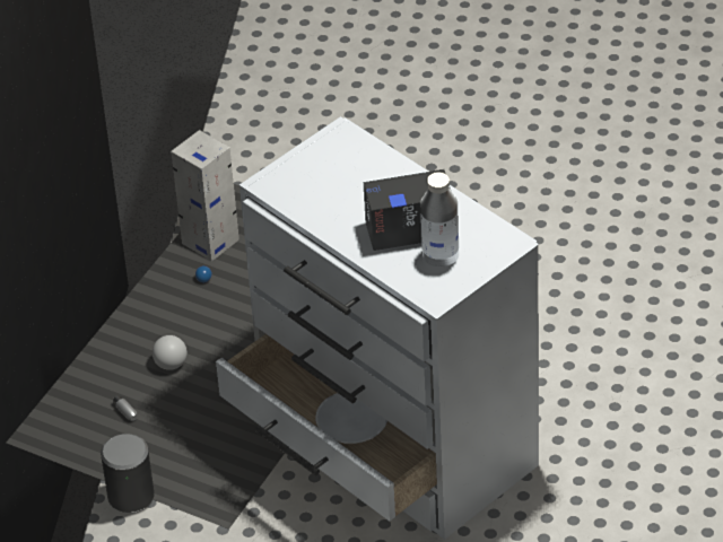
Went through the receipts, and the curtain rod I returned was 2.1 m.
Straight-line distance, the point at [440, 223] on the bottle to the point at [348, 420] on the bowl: 0.48 m.
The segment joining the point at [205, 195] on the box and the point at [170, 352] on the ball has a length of 0.29 m.
